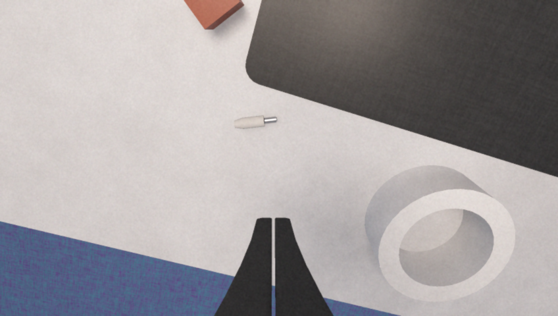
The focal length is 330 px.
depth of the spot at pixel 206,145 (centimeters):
28.9
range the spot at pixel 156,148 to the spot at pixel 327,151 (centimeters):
15
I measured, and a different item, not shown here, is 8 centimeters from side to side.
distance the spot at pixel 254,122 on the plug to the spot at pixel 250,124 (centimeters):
0.4
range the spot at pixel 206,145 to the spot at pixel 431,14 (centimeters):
20.7
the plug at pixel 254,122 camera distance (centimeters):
27.1
